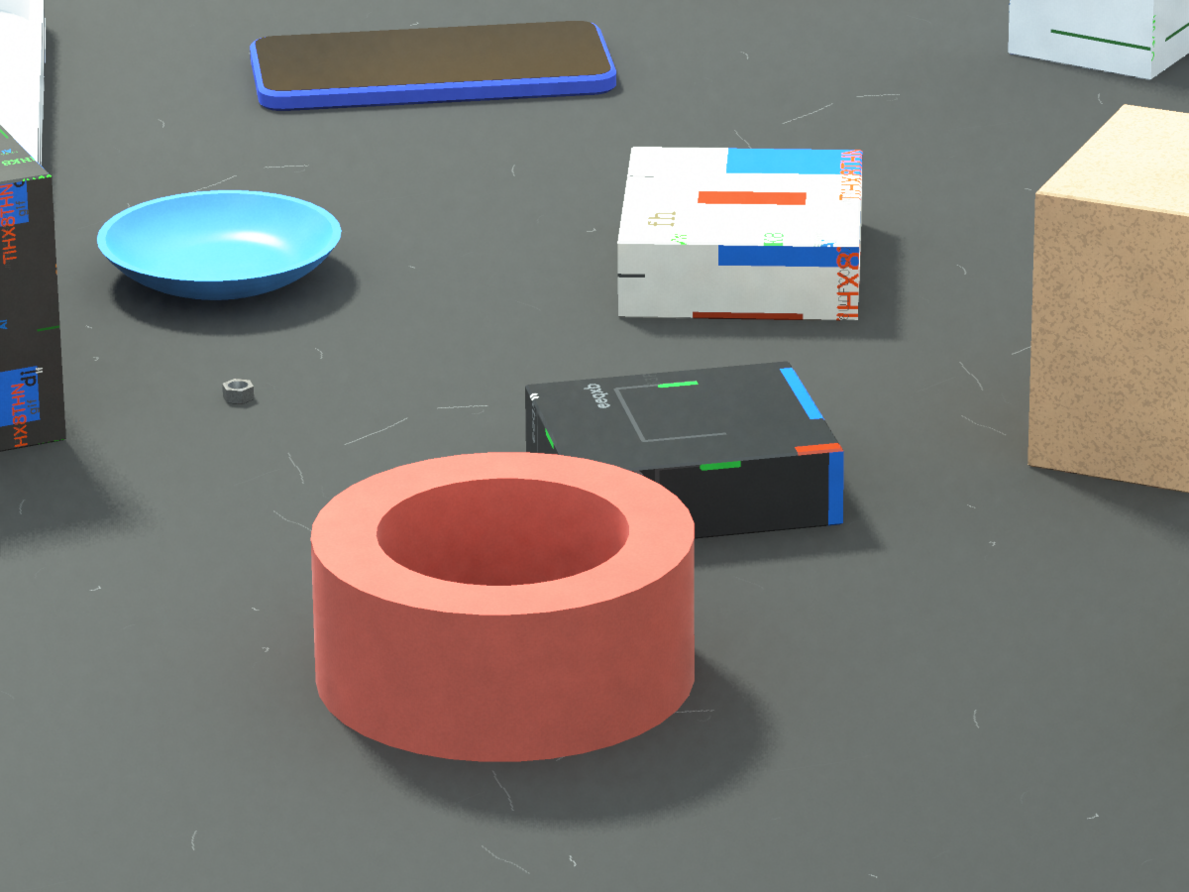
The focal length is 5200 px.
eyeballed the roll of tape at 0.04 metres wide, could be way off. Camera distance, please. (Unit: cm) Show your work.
True size ≈ 11.3 cm
Endpoints: (313, 607), (694, 607)
Size in the image = 694 - 313 = 381 px
Distance from the camera = focal length · true size / size in the image = 5200 · 11.3 / 381 = 154.2 cm
